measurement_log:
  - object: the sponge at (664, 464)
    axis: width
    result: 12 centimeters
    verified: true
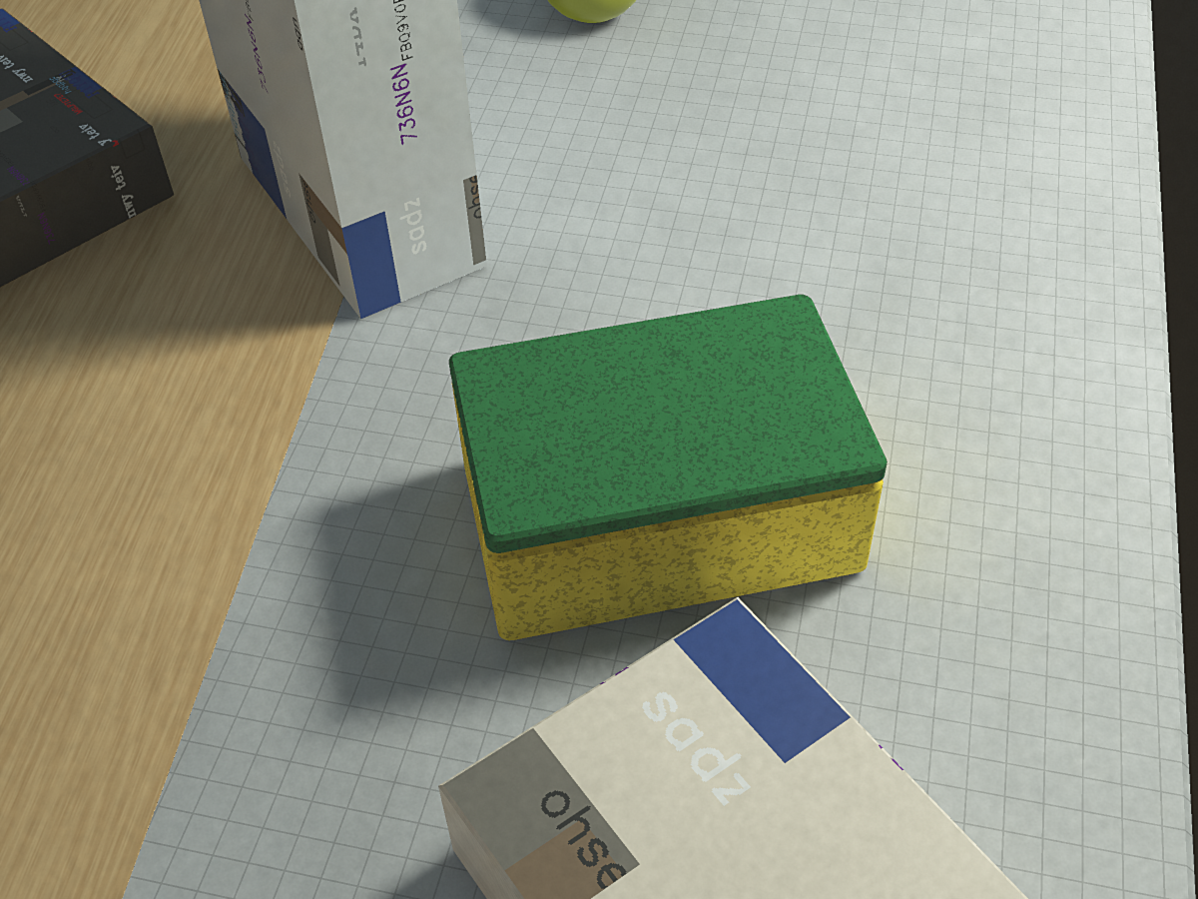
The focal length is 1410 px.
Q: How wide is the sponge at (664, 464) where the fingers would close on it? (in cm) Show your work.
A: Physical size = 12.0 cm (your figure)
No estimate is needed, so the answer is 12.0 cm.
